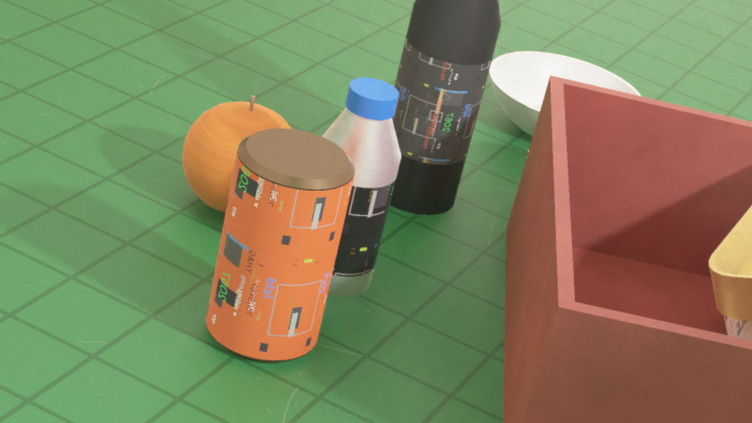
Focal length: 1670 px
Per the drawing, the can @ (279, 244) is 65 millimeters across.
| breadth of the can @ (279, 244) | 65 millimeters. |
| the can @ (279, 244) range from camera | 914 millimeters. |
